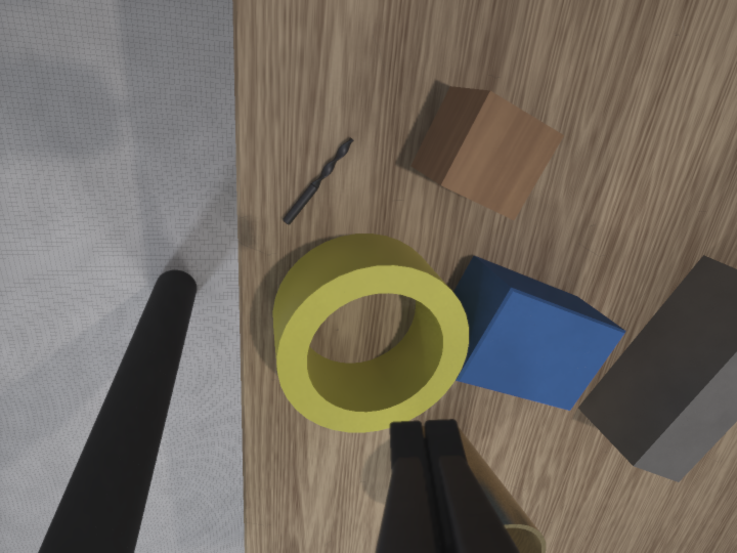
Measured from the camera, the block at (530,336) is 26.2cm away.
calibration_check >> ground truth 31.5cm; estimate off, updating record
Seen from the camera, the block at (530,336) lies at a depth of 31.5cm.
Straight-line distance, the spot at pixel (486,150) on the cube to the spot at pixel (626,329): 26.6cm.
